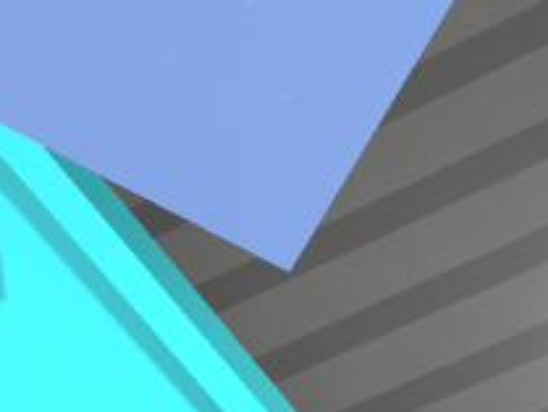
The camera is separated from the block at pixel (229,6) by 100 millimeters.
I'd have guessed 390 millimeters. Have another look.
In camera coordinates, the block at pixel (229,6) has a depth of 100 millimeters.
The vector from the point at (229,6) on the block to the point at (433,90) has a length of 50 millimeters.
